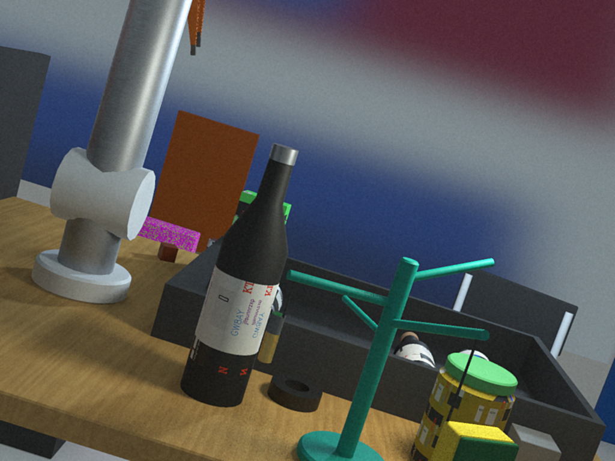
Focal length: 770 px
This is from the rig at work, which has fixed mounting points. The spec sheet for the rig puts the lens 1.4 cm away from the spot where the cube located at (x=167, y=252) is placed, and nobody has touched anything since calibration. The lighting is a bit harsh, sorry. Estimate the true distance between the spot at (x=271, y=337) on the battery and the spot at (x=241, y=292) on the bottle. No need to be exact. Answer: ~0.11 m.
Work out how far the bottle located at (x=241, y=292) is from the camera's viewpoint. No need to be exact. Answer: ~0.84 m.
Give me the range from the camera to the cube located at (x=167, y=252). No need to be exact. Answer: That 1.4 cm doesn't fit this picture. I'd estimate 1.4 m.
